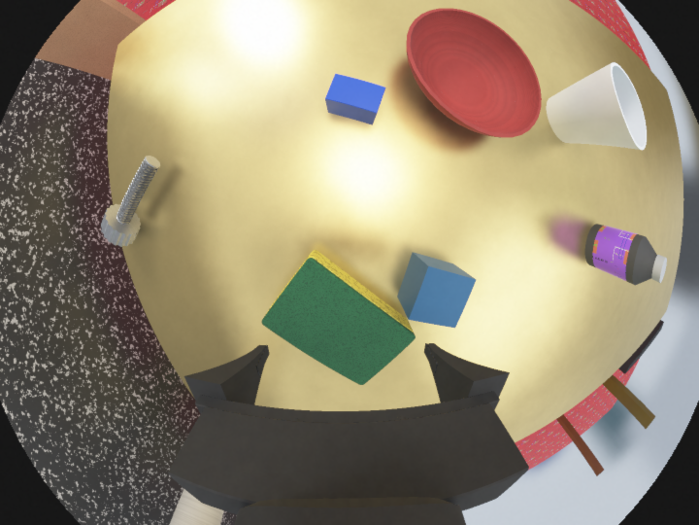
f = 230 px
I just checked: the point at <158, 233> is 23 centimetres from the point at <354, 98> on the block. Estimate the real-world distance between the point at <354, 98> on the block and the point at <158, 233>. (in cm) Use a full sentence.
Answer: Measured point to point, the point at <354, 98> on the block and the point at <158, 233> are 23 cm apart.
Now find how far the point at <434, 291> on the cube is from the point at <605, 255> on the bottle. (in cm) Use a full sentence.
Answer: Going straight from the point at <605, 255> on the bottle to the point at <434, 291> on the cube covers 25.7 cm.
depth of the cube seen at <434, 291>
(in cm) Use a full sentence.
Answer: The cube seen at <434, 291> sits 16.3 cm from the camera.
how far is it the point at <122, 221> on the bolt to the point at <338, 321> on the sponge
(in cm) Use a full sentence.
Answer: The vector from the point at <122, 221> on the bolt to the point at <338, 321> on the sponge has a length of 24.1 cm.
